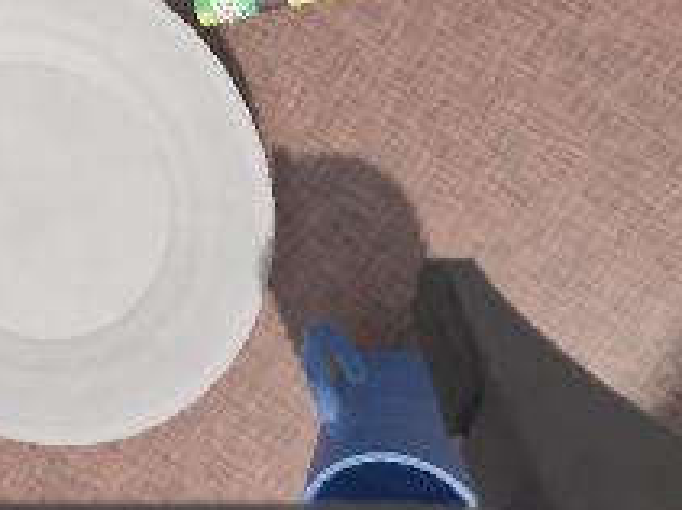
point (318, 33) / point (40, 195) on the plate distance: 15.7 cm.
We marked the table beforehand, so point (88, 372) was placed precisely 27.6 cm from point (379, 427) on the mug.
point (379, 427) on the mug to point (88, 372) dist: 27.6 cm.
